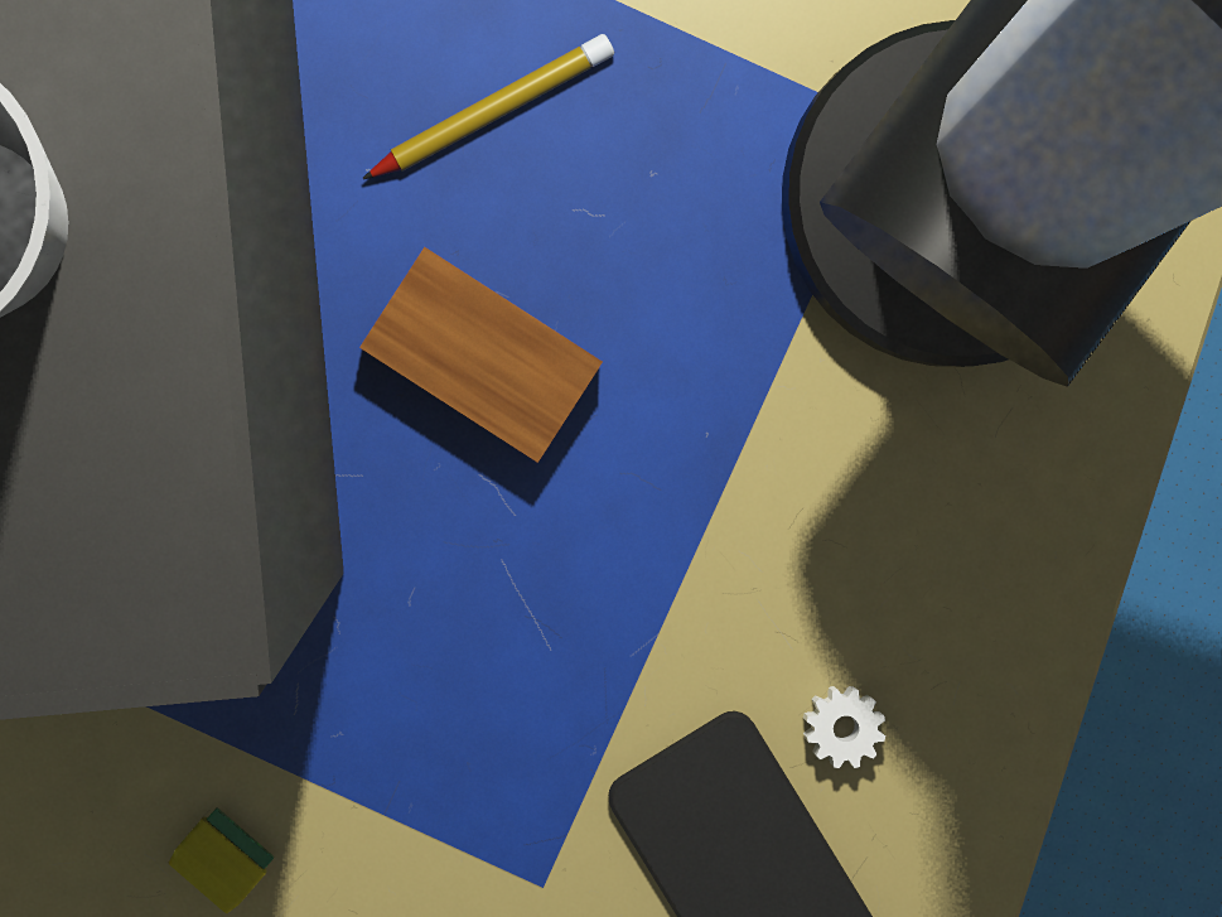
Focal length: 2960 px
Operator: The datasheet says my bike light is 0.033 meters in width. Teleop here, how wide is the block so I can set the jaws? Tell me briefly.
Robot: I'd estimate 0.05 meters.
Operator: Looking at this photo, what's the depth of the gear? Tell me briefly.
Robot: Close to 1.21 meters.
